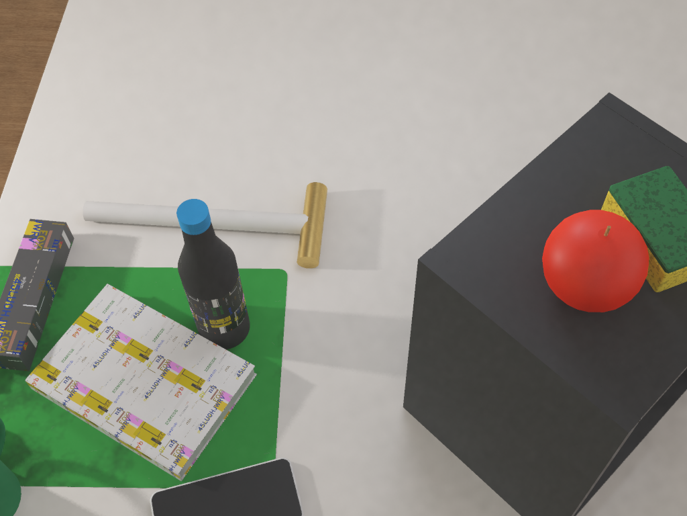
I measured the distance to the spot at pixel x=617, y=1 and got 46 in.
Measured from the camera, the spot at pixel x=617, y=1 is 46 in away.
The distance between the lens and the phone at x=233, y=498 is 32 in.
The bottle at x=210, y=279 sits 31 in from the camera.
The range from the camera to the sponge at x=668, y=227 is 24 in.
